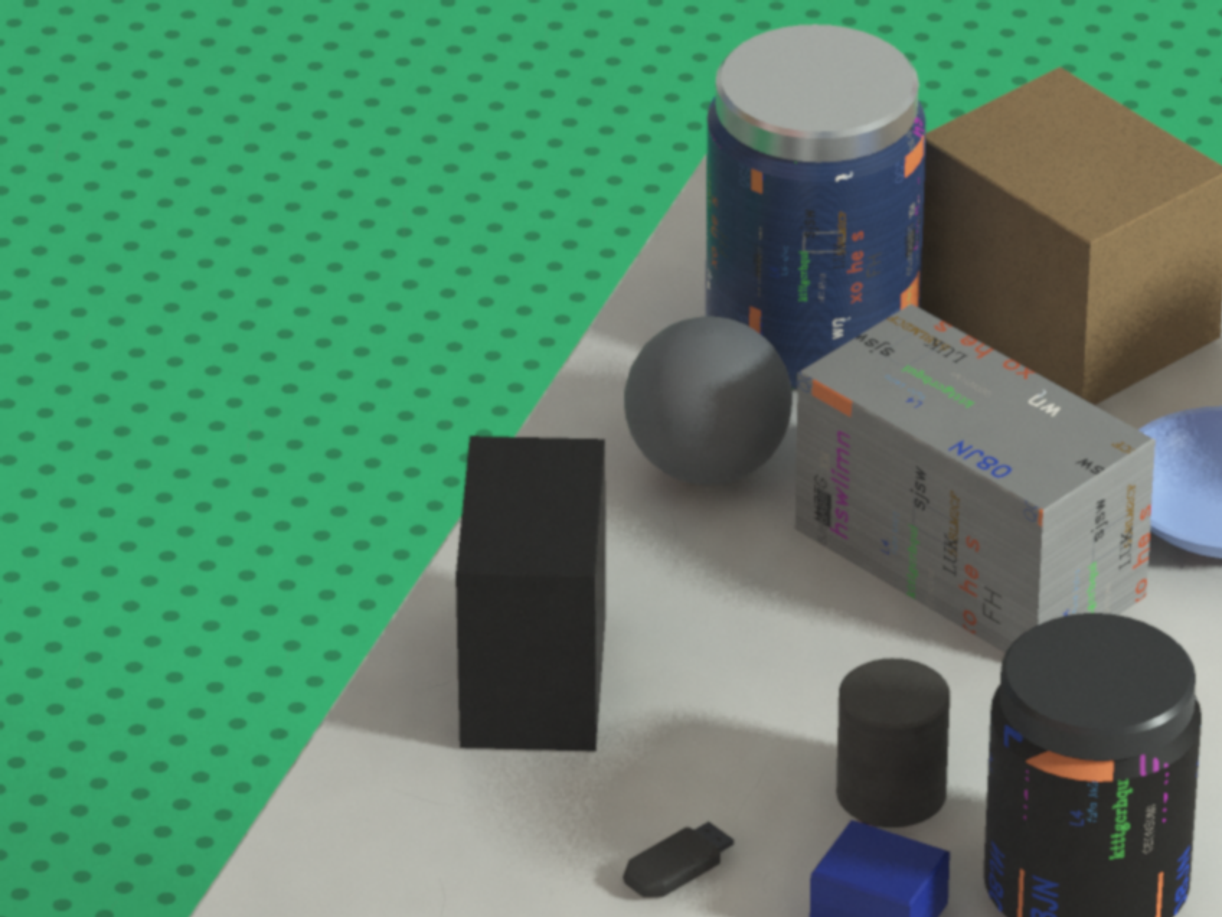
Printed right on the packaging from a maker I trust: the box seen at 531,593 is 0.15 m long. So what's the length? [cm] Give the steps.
Actual size = 15.0 cm (given)
So the length is 15.0 cm.
